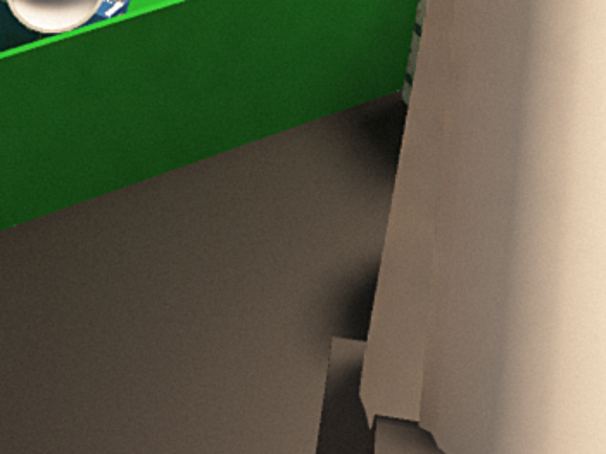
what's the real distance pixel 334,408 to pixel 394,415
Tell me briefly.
Just about 4cm.
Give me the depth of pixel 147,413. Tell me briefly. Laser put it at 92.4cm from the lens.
92.4cm.
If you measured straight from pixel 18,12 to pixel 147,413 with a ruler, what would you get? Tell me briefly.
Straight line: 28.6cm.
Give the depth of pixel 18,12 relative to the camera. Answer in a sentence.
The camera is 94.6cm from pixel 18,12.
